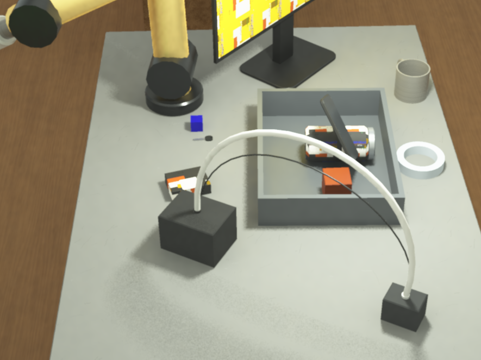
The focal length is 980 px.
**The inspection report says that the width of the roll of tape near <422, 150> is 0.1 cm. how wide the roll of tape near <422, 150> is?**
About 0.1 meters, going by the photo. Is 0.1 cm a typo?

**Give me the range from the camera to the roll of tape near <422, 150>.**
Depth: 2.23 meters.

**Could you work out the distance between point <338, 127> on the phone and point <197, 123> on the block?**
Roughly 0.37 meters in a straight line.

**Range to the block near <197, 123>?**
I'd say 2.29 meters.

